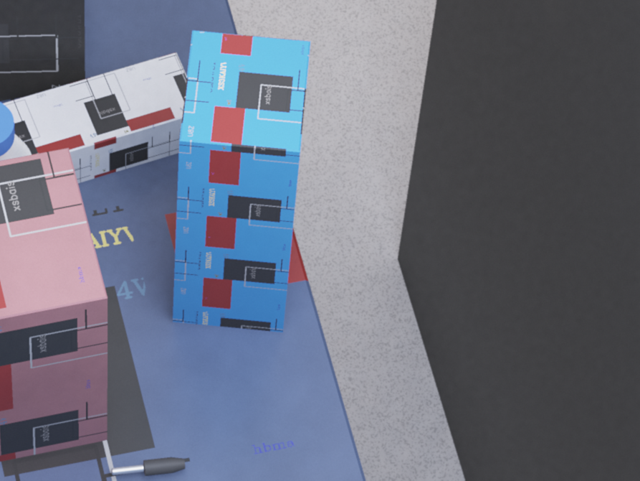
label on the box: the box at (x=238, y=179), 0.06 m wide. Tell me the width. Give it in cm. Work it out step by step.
True size = 6.0 cm, as given
Answer: 6.0 cm
